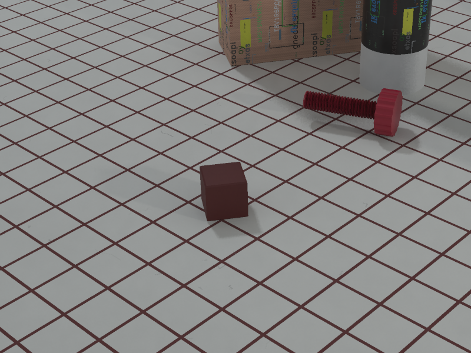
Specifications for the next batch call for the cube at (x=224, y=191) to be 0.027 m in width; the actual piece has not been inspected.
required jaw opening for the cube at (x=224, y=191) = 0.033 m
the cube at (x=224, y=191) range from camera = 0.625 m
